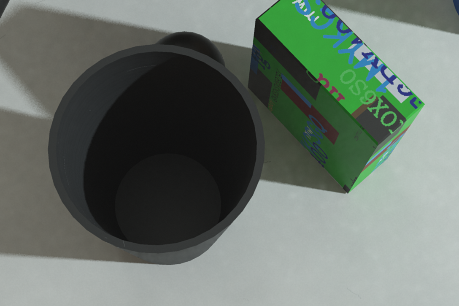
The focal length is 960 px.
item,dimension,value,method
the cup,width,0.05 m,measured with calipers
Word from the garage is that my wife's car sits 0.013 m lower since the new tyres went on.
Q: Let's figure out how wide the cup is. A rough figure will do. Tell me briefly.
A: 0.05 m, as you mentioned.
